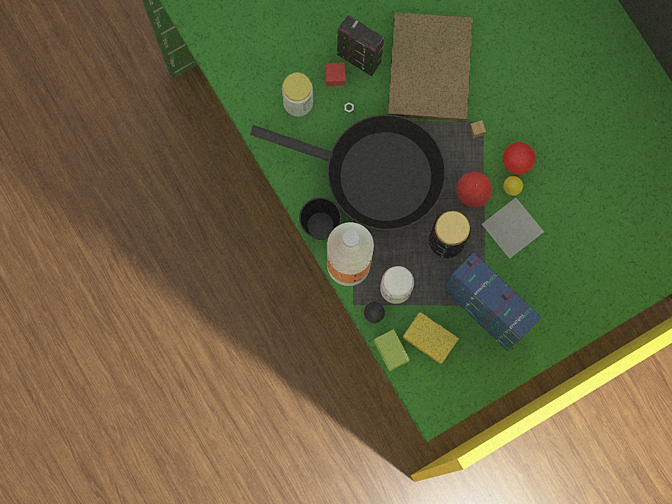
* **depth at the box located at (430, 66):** 3.1 m
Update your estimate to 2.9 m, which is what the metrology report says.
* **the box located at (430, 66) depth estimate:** 2.9 m
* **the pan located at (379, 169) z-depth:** 2.9 m
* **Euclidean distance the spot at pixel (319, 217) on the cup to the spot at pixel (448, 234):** 0.3 m
